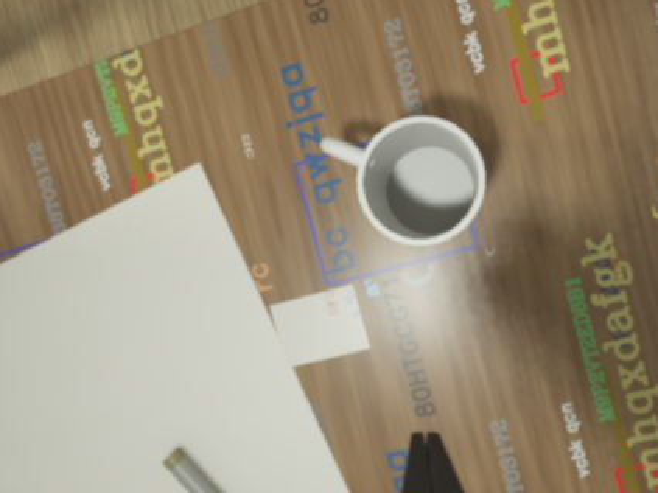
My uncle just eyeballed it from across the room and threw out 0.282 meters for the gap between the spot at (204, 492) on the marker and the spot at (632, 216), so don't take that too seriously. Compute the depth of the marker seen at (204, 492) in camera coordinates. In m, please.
0.446 m

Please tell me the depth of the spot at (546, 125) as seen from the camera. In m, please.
0.388 m

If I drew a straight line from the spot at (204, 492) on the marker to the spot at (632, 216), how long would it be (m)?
0.389 m

